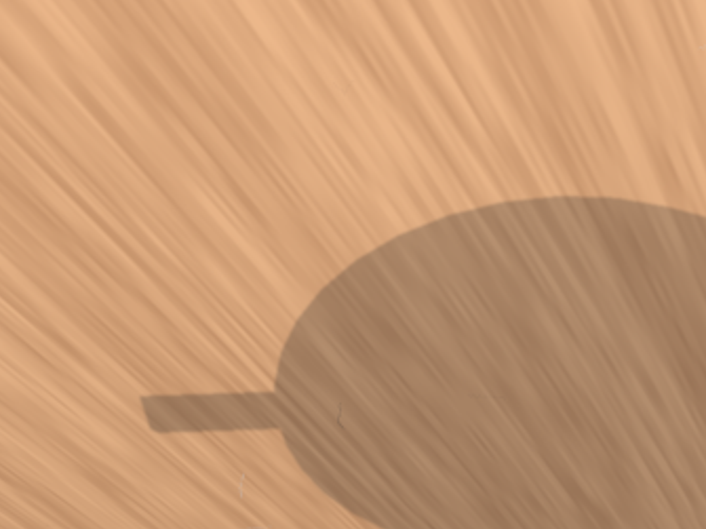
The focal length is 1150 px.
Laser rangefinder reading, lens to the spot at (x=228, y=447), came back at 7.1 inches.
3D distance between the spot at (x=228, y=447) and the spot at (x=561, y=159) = 2.9 inches
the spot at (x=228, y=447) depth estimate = 7.1 inches
